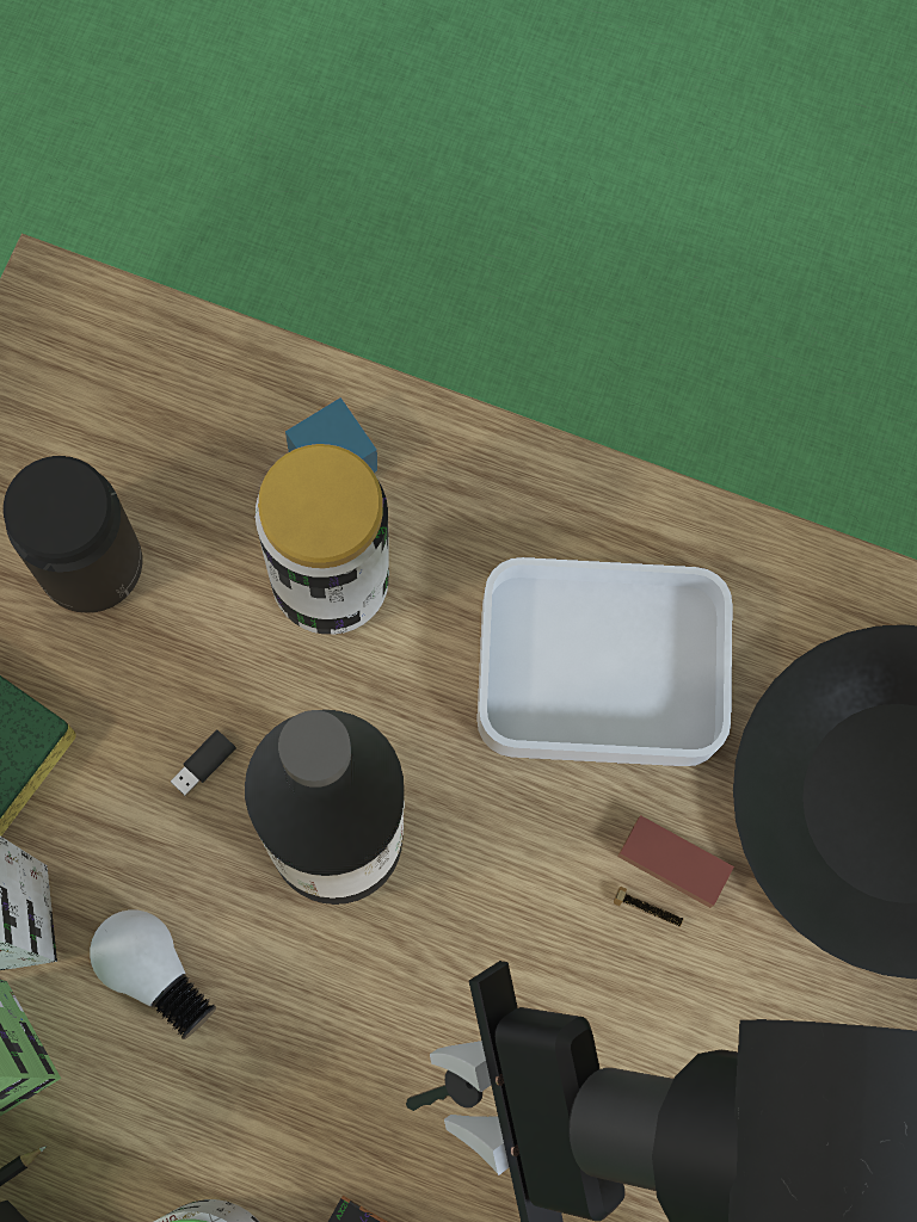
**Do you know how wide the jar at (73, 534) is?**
60 mm

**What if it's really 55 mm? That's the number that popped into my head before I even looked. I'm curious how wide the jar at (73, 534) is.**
60 mm

